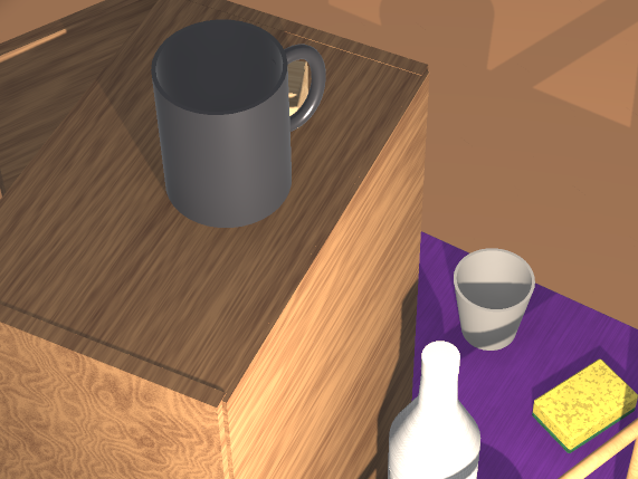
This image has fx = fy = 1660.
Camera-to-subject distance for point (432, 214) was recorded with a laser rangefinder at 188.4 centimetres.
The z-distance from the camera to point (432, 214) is 188.4 centimetres.
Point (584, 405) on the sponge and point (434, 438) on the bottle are 21.8 centimetres apart.
